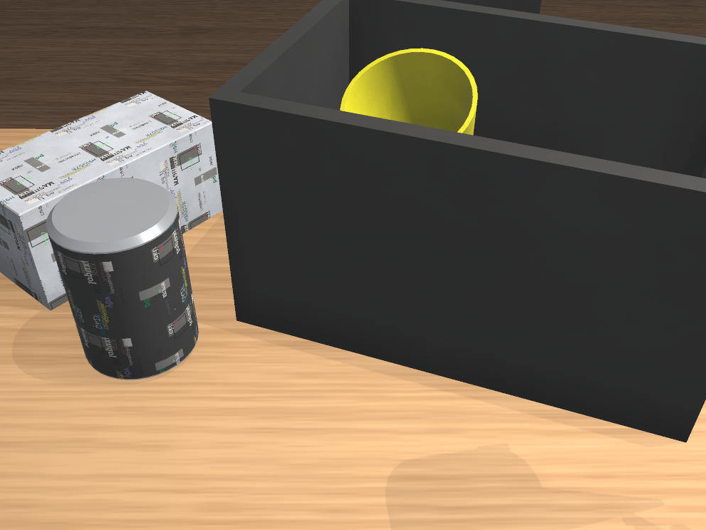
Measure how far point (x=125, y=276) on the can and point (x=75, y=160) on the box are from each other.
~14.9 cm
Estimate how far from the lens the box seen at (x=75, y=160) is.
~53 cm
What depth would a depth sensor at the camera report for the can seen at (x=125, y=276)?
~42.5 cm
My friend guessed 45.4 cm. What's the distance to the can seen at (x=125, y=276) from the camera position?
~42.5 cm
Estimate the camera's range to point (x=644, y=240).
~37.3 cm
